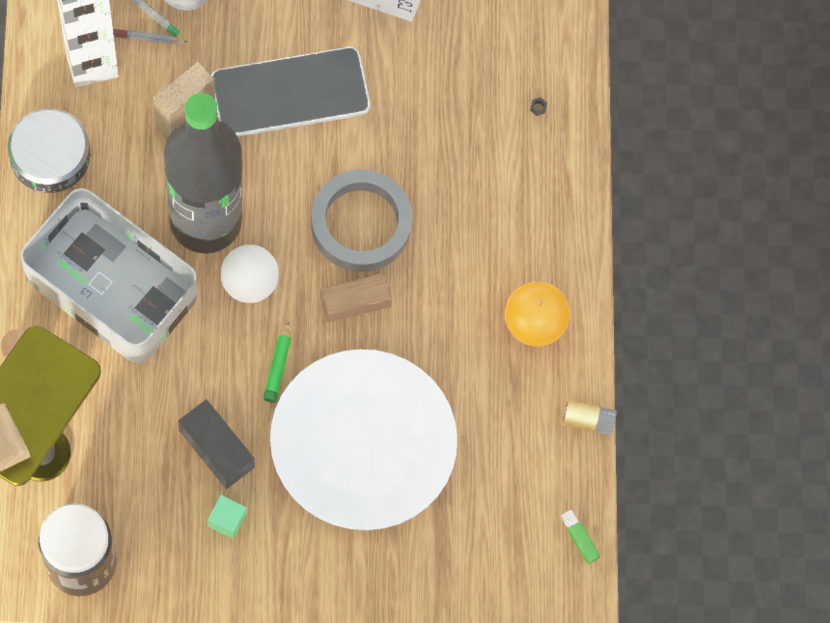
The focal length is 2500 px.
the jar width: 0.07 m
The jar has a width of 0.07 m.
